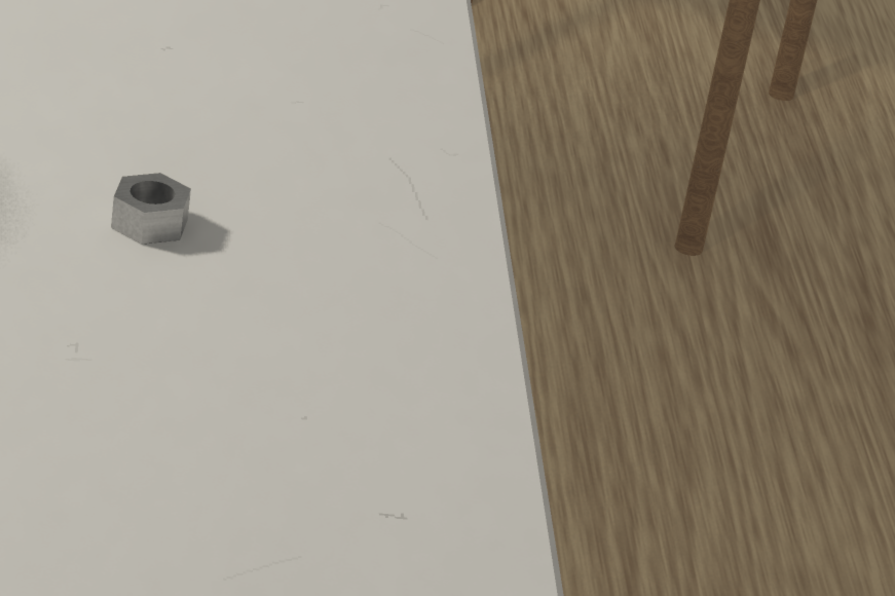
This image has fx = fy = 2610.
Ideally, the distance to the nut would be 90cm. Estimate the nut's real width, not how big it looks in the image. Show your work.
Distance ≈ 70.0 cm
Endpoints: (113, 204), (187, 212)
Span in pixels = √((187 − 113)² + (212 − 204)²) = 74 px
Real span = distance × span in pixels / focal length = 70.0 × 74 / 2610 = 2.0 cm
